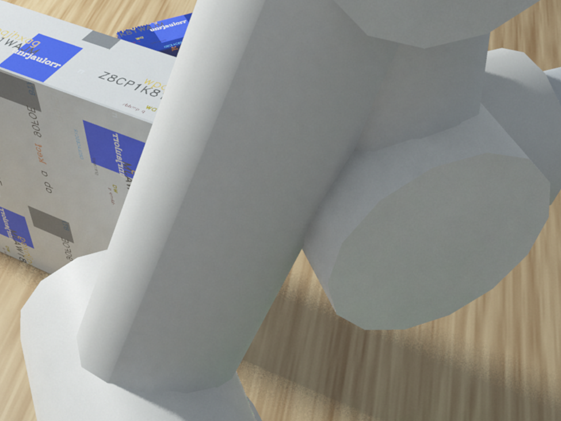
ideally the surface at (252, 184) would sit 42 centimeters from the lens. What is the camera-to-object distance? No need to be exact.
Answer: about 31 centimeters
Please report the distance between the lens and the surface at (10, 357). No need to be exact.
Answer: about 57 centimeters
